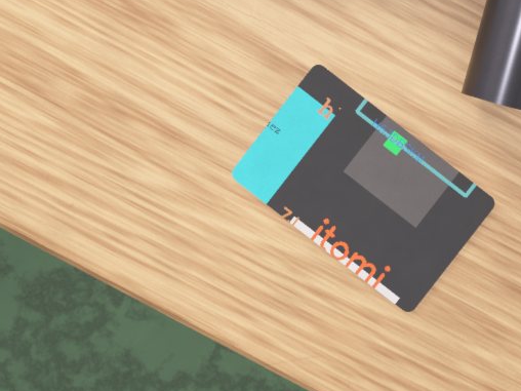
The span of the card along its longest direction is 9 cm.
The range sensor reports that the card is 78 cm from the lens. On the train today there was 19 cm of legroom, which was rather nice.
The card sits 78 cm from the camera.
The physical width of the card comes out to 5 cm.
